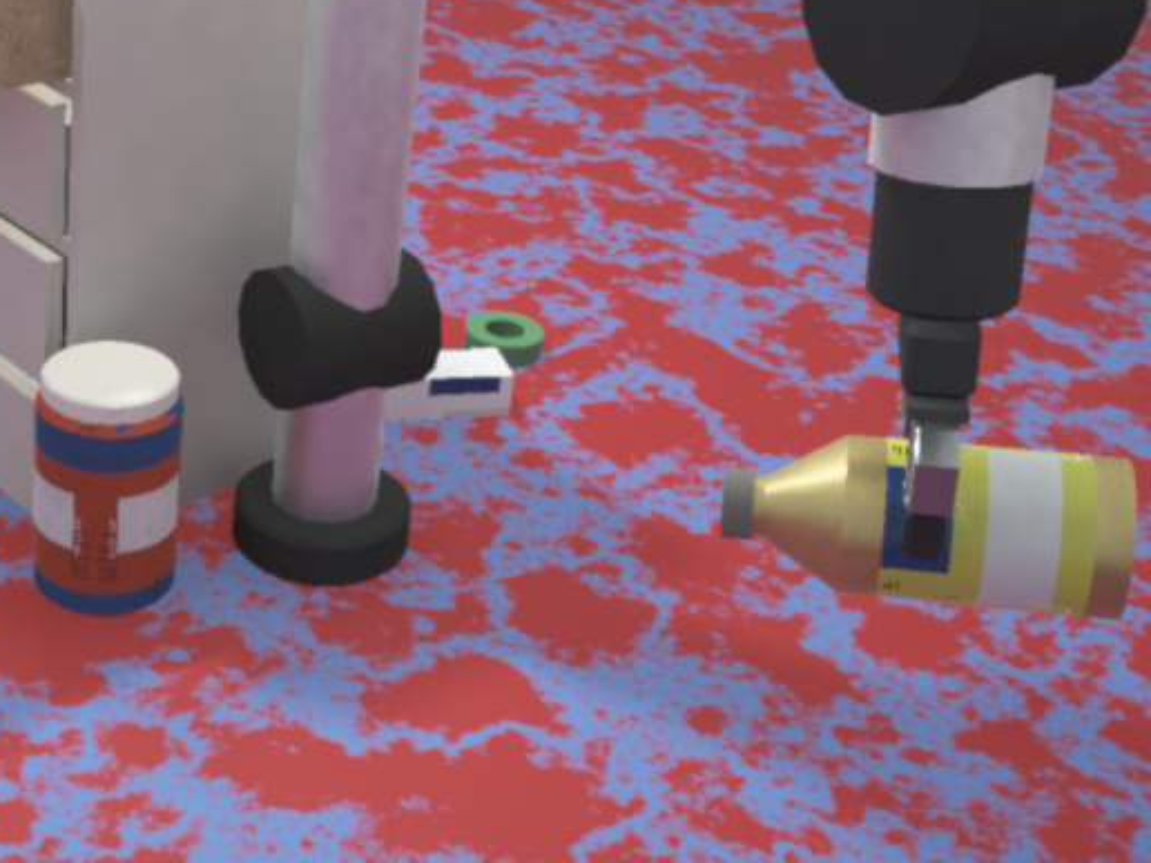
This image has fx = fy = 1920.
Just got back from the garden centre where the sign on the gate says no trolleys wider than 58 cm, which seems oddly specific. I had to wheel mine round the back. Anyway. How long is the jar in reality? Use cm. 16.5
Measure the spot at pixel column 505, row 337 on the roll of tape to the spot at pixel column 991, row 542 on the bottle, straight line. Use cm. 80.2
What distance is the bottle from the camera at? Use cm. 77.4
